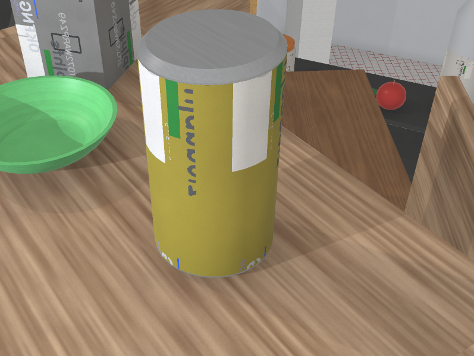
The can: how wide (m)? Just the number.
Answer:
0.06
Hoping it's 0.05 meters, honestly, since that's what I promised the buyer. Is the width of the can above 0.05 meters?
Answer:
yes
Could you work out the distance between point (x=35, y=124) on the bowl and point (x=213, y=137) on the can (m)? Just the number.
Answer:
0.22
